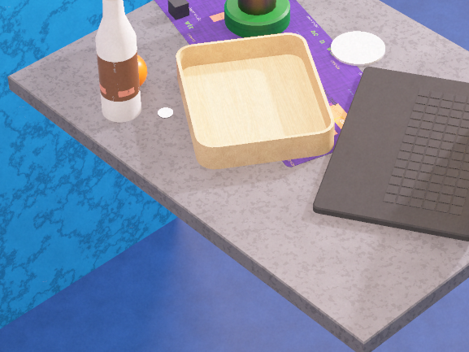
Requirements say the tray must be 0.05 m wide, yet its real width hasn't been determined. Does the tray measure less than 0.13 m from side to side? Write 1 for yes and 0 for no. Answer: 0
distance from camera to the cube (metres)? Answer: 2.57
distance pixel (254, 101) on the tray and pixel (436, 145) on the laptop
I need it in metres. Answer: 0.3
